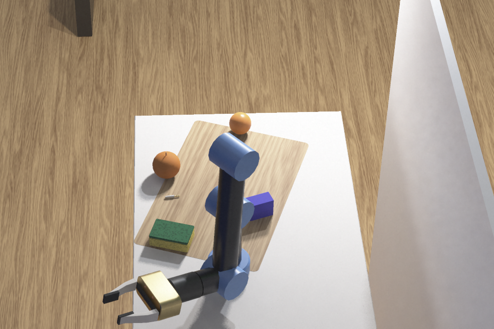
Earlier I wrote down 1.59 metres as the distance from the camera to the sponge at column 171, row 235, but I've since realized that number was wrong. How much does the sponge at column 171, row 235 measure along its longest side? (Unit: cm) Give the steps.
Depth ≈ 312.8 cm
Edges: (150, 231), (192, 239)
Size in pixels = √((192 - 150)² + (239 - 231)²) = 43 px
Focal length ≈ 1350 px
Actual size = depth · size in pixels / focal length = 312.8 · 43 / 1350 = 10.0 cm
